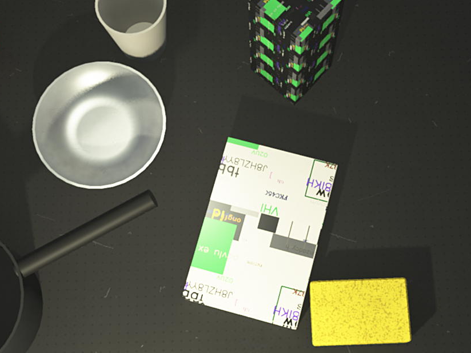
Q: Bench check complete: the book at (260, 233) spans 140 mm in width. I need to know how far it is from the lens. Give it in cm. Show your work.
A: Physical span = 14.0 cm (as stated)
Endpoints: (204, 218), (316, 247)
Span in the image = sqrt((316 - 204)**2 + (247 - 218)**2) = 116 px
Focal length ~ 850 px
Depth = focal length * physical span / span in the image = 850 * 14.0 / 116 = 102.6 cm
